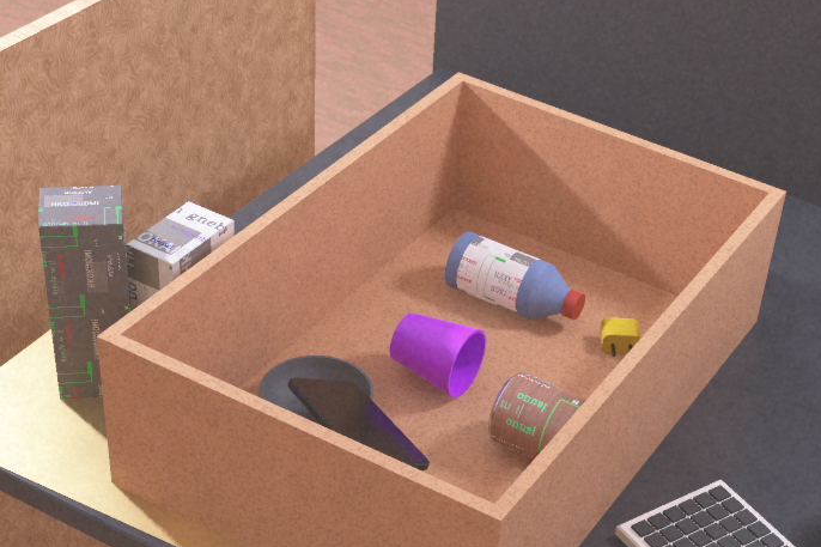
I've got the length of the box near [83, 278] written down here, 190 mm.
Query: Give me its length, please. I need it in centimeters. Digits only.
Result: 19
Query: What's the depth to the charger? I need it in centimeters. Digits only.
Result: 154
